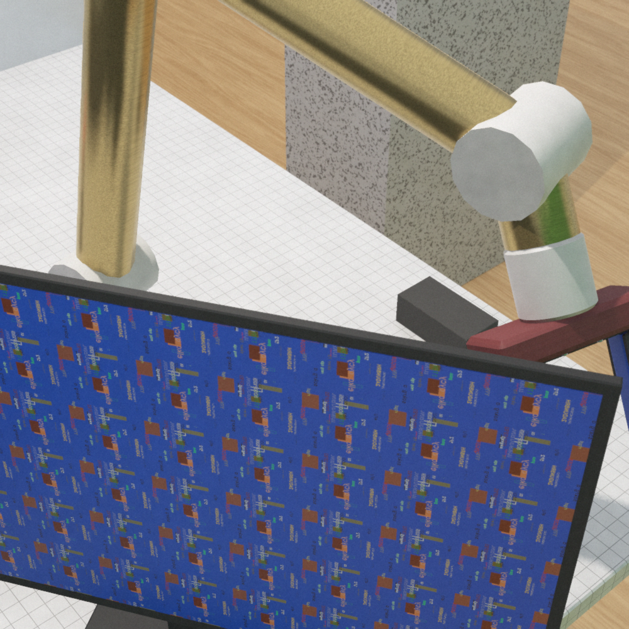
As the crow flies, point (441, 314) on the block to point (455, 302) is 0.027 meters.
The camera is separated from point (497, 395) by 0.617 meters.
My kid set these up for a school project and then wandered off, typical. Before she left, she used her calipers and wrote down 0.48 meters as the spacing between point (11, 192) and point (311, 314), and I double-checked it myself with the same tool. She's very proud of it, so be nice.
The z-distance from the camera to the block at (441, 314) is 1.22 meters.
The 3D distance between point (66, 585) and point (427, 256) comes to 1.727 meters.
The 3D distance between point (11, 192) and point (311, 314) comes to 0.48 meters.
